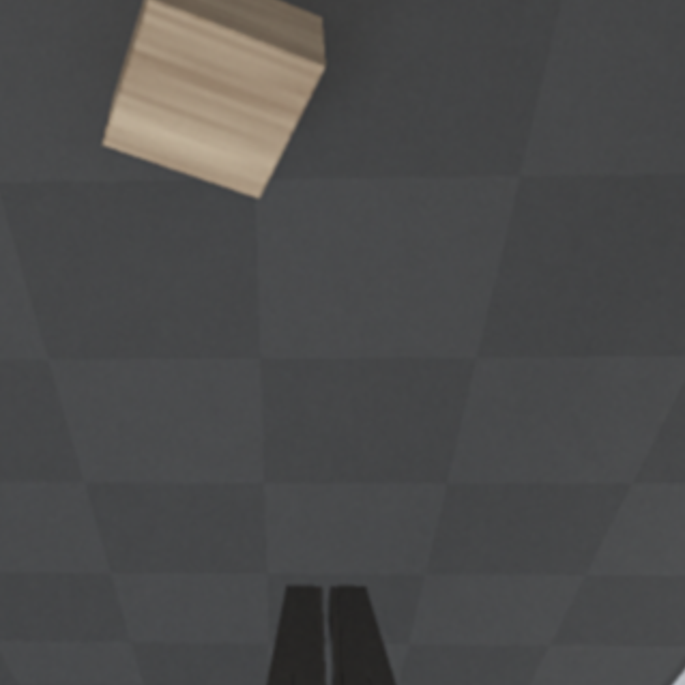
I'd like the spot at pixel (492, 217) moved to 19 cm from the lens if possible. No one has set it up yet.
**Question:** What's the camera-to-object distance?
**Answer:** 20 cm

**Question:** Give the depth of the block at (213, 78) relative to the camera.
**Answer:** 15.1 cm

